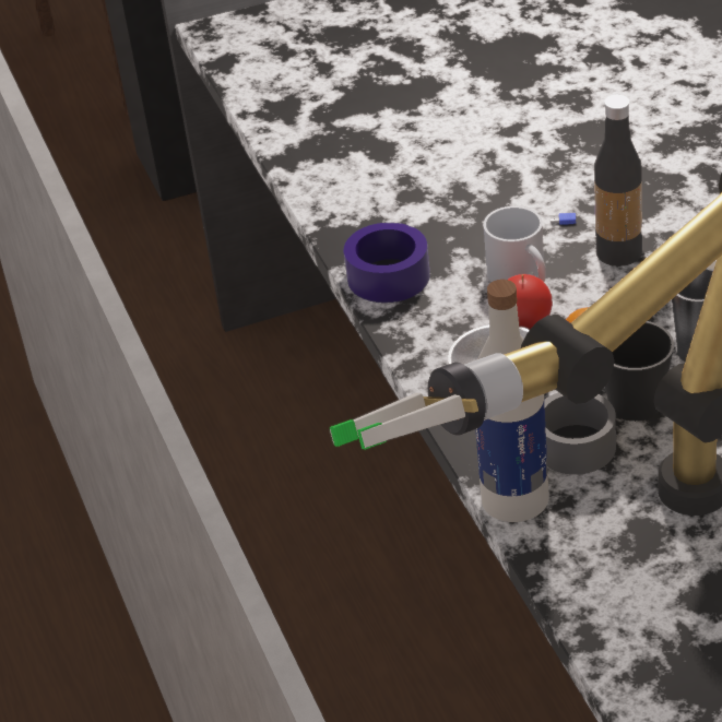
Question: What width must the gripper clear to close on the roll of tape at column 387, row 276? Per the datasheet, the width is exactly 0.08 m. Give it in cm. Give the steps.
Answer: True size = 8.0 cm (given)
No estimate is needed, so the answer is 8.0 cm.
